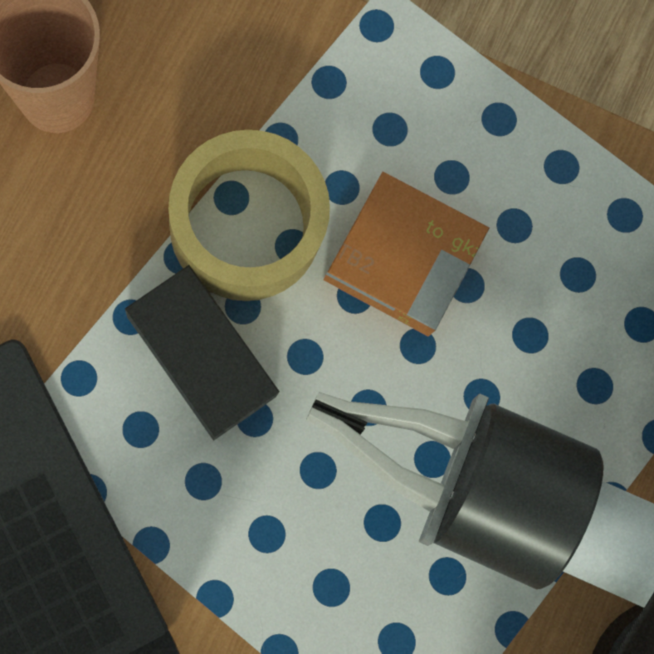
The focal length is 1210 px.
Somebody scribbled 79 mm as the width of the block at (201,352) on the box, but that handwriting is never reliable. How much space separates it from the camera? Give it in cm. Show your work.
Real size ≈ 5.0 cm
Edges: (167, 375), (234, 329)
Apparent size = √((234 - 167)² + (375 - 329)²) = 81 px
Depth = focal length · real size / apparent size = 1210 · 5.0 / 81 = 74.7 cm
